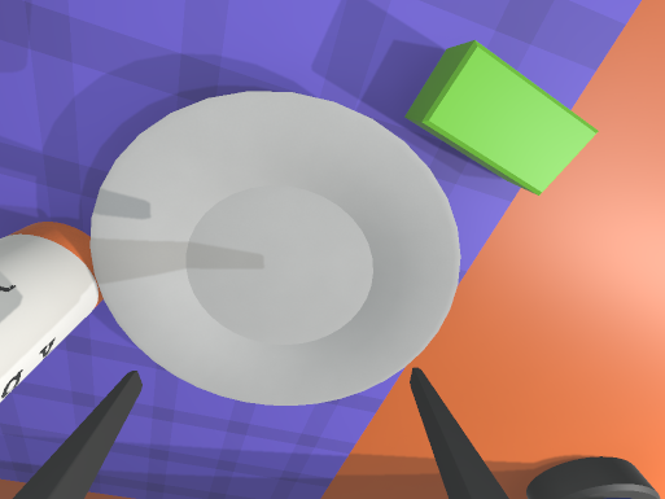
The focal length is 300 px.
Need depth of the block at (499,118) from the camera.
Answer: Looks like 10.7 cm.
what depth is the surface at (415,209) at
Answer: The camera is 13.2 cm from the surface at (415,209).
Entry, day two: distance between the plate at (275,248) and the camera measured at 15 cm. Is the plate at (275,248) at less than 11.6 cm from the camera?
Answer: no
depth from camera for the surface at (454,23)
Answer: 11.6 cm from the camera.
